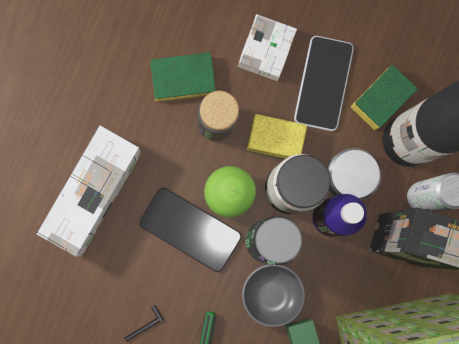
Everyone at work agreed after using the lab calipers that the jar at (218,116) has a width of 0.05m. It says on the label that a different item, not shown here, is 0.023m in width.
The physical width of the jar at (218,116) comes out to 0.05m.
